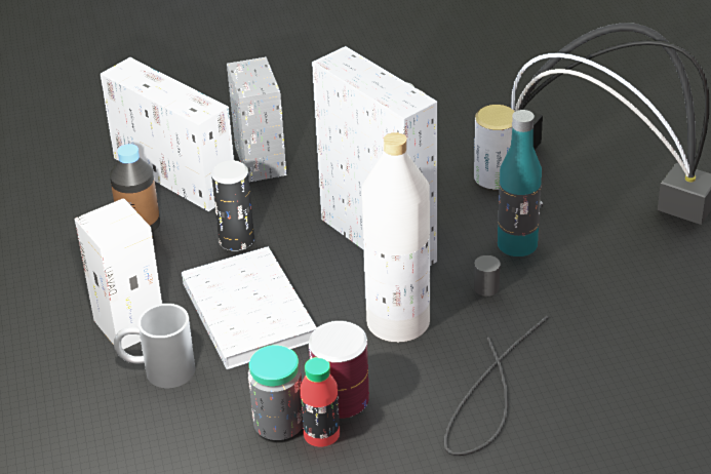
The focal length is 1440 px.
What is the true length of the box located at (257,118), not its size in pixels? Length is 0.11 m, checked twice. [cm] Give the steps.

True size = 11.0 cm (as stated)
There's nothing to calculate: the length is 11.0 cm.
